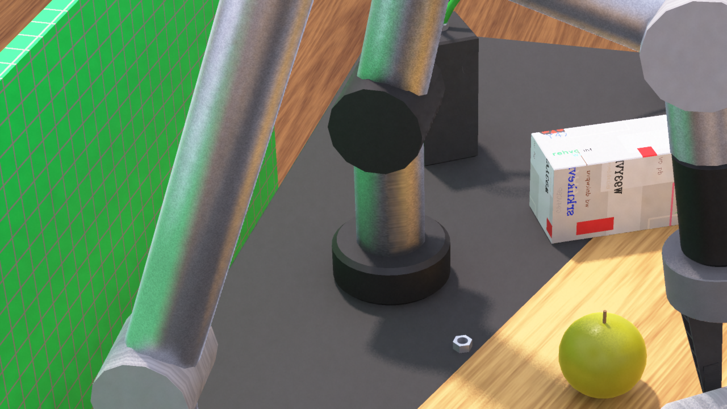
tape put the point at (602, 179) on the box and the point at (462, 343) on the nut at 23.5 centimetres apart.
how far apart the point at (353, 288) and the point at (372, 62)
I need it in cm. roughly 23.3 centimetres
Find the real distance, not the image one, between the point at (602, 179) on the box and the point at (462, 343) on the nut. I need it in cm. 23.5 centimetres
